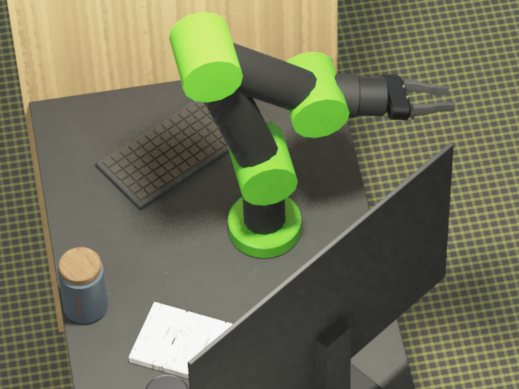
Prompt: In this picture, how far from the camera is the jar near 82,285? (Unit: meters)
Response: The camera sees the jar near 82,285 at a depth of 4.17 metres.

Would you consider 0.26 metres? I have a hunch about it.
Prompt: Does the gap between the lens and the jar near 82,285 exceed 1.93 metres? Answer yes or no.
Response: Yes

